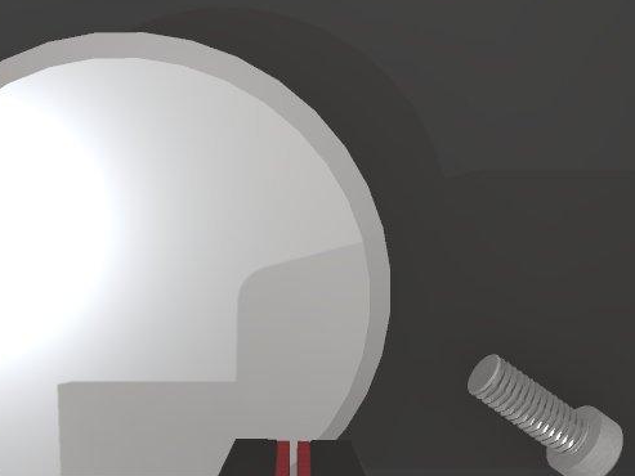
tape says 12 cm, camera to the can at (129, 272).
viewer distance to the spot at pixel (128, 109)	11.5 cm
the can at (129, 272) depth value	12 cm
